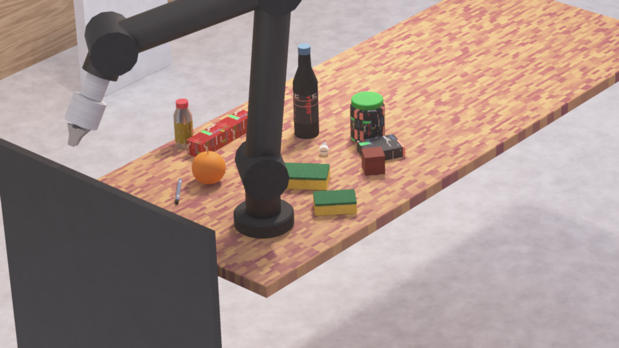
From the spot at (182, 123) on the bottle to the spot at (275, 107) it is 52 cm.
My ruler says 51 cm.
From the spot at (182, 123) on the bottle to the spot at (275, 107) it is 51 cm.
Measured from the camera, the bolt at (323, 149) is 471 cm away.
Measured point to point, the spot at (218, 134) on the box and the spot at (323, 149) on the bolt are 25 cm apart.
